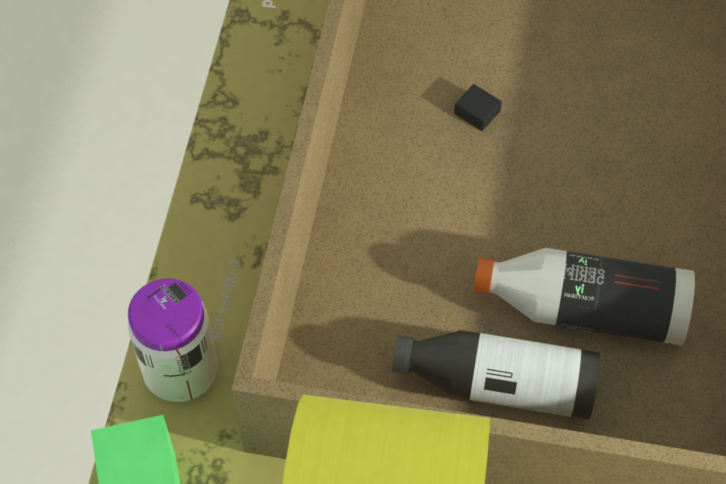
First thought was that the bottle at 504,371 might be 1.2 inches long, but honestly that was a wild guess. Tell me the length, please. 6.3 inches
